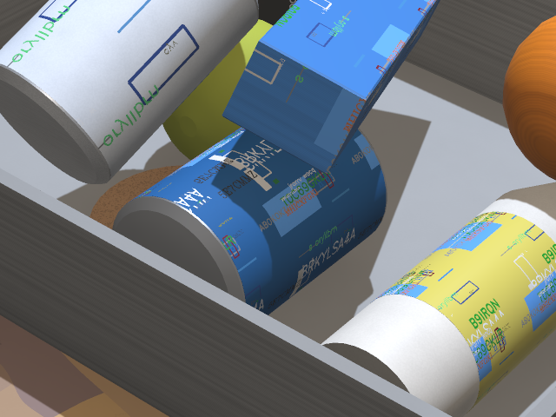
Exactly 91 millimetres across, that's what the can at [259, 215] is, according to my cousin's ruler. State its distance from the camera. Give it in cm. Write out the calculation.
Real span = 9.1 cm (as stated)
Endpoints: (214, 145), (307, 284)
Span in the image = √((307 - 214)² + (284 - 145)²) = 167 px
Focal length ≈ 1860 px
Depth = focal length · real span / span in the image = 1860 · 9.1 / 167 = 101.4 cm
